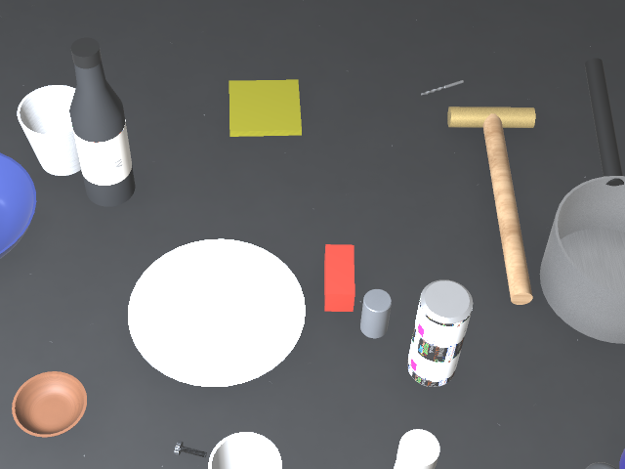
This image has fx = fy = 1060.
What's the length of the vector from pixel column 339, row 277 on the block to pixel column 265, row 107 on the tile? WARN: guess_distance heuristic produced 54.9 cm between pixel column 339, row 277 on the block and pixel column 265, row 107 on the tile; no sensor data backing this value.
Roughly 30.3 cm in a straight line.
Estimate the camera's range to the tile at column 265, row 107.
It's roughly 139.1 cm from the lens.
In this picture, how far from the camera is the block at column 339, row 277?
It's about 119.8 cm away.
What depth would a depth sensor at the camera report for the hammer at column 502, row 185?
Its depth is about 130.3 cm.
